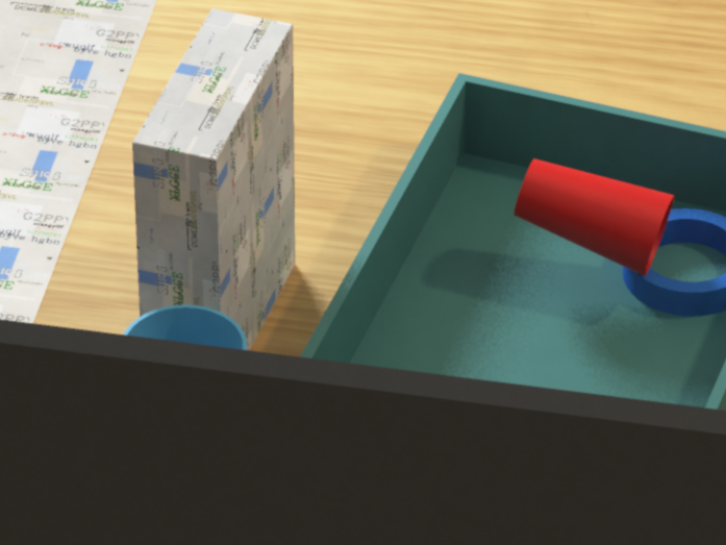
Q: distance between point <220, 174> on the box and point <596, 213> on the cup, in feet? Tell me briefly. approx 1.1ft
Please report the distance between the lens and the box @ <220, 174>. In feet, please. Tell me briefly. Approximately 9.3ft.
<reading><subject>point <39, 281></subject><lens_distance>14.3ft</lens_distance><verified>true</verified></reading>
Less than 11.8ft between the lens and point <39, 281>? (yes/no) no
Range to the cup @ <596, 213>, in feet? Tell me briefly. The camera is 9.8ft from the cup @ <596, 213>.
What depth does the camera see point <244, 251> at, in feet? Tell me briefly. It's 9.6ft away.
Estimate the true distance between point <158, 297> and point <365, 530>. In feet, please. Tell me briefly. Straight line: 2.1ft.
